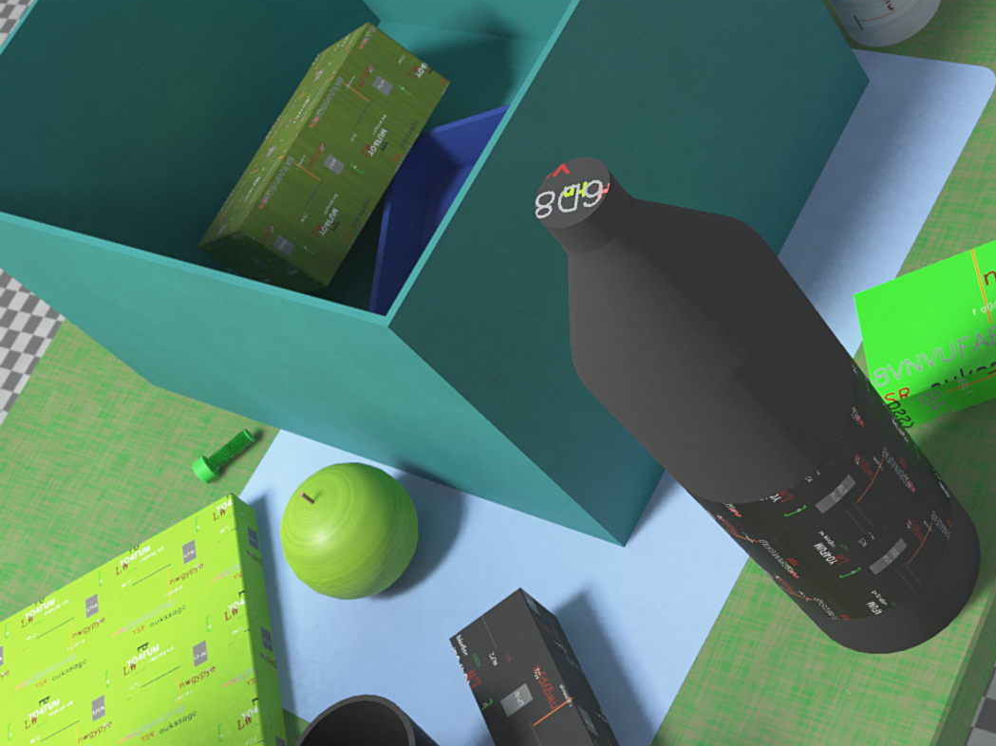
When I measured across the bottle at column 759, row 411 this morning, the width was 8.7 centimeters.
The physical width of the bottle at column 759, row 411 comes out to 8.7 centimeters.
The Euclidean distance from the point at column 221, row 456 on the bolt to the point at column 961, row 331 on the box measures 47.9 centimeters.
